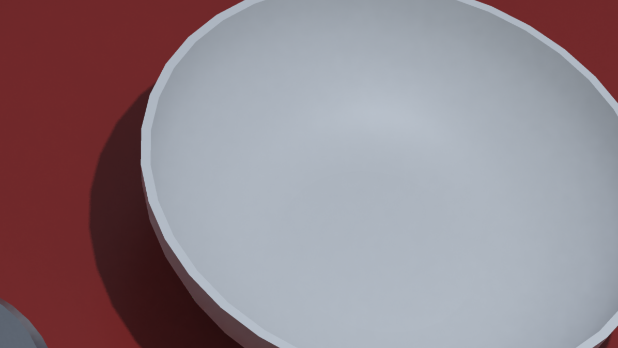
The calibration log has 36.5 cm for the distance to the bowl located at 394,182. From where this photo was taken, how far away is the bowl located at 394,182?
36.5 cm.
